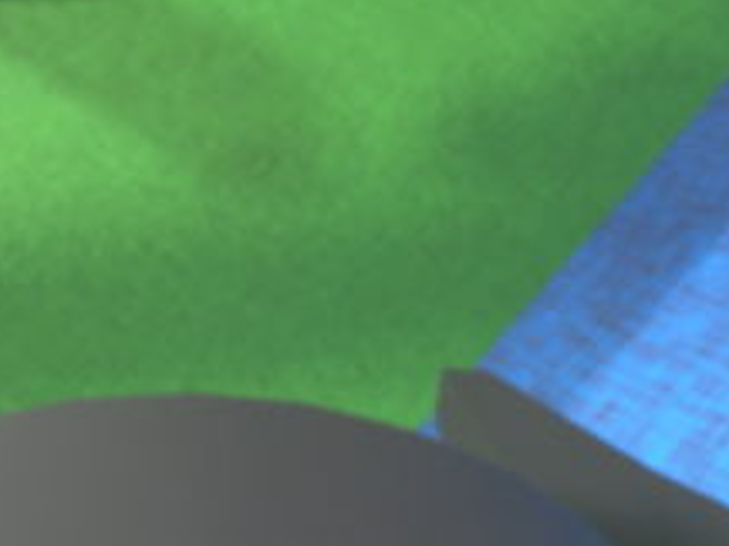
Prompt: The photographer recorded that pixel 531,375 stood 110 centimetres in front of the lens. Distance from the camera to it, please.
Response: You said it's 110 centimetres.

